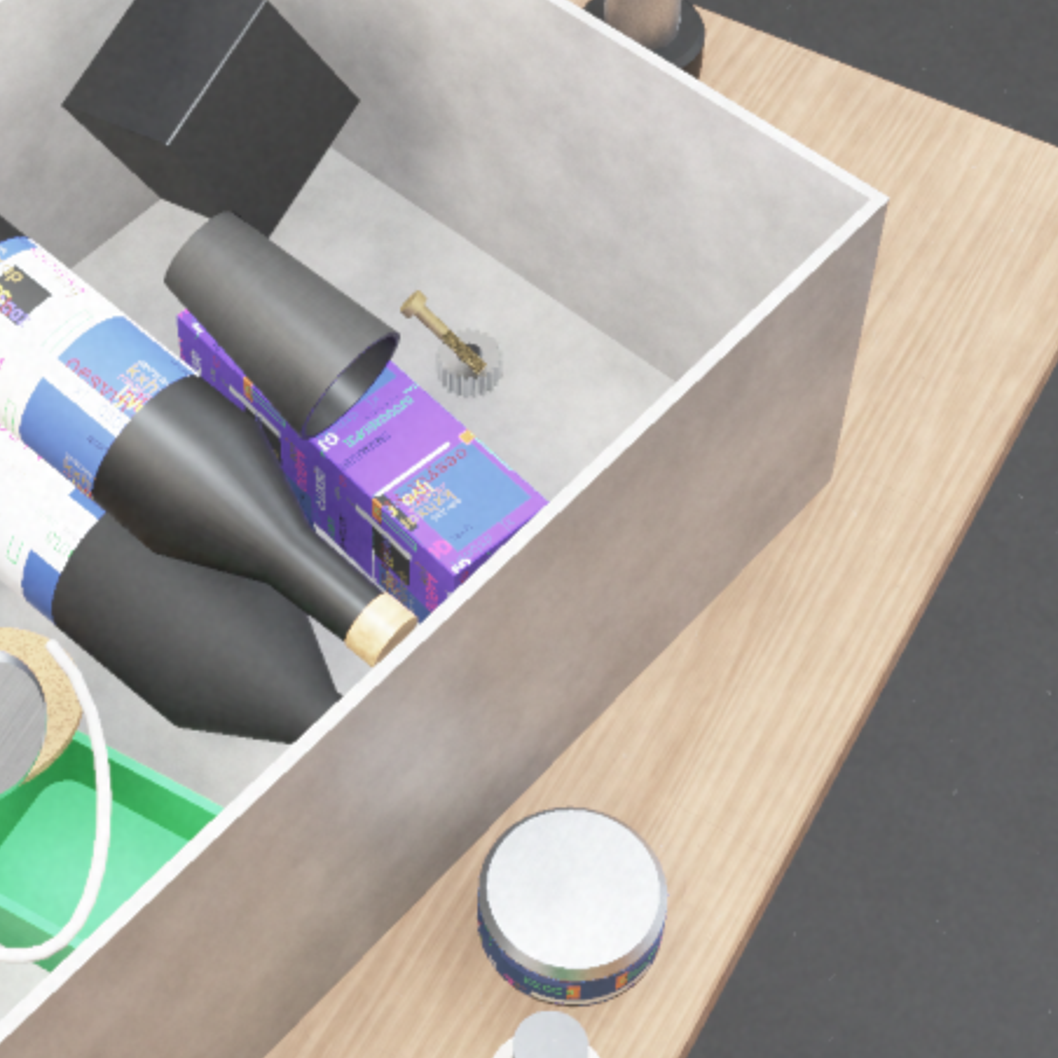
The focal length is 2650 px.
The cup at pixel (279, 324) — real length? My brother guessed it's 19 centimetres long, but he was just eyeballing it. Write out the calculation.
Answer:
Depth: about 129.1 cm
Endpoints: (196, 231), (362, 397)
Apparent size = sqrt((362 - 196)^2 + (397 - 231)^2) = 235 px
Actual size = depth * apparent size / focal length = 129.1 * 235 / 2650 = 11.4 cm
